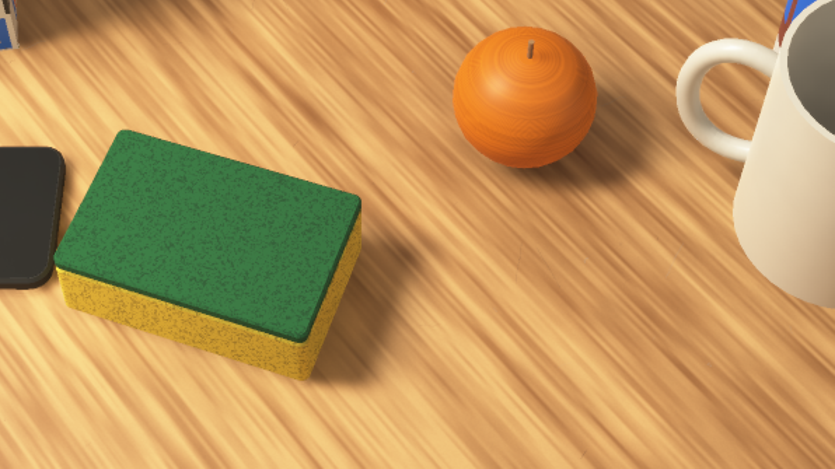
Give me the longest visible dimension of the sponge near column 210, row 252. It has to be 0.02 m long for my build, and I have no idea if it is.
0.117 m
